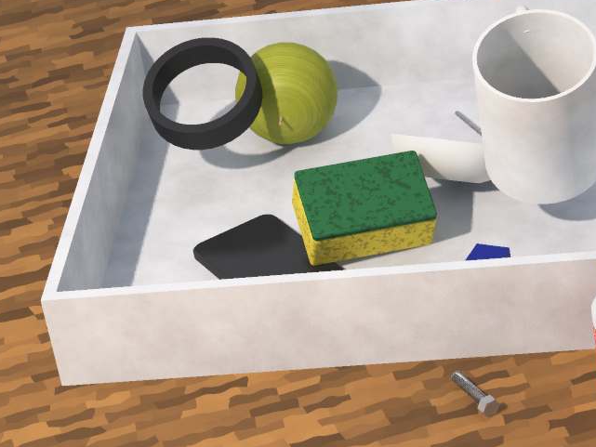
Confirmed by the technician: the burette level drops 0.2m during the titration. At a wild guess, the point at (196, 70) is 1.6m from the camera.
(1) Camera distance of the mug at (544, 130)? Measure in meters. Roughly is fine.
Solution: approx. 1.9m
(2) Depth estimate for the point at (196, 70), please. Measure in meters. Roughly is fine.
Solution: approx. 2.2m
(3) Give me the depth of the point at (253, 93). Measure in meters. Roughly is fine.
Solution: approx. 2m
